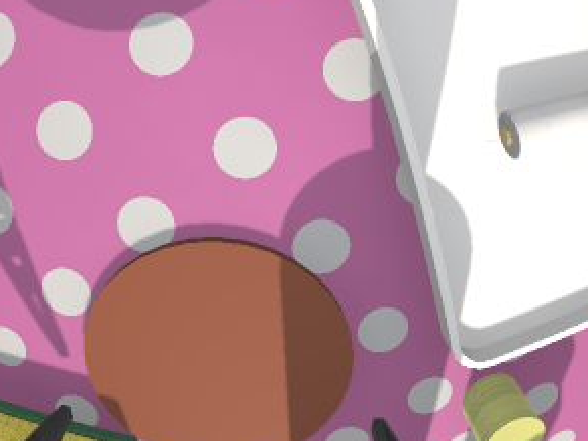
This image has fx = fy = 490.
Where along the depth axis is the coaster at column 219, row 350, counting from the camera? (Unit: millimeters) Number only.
156
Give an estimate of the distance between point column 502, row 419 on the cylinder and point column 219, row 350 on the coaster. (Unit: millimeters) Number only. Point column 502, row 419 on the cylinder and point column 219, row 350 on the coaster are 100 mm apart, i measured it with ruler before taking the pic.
100
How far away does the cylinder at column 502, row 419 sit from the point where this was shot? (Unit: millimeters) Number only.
148
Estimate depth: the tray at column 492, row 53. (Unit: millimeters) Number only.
127
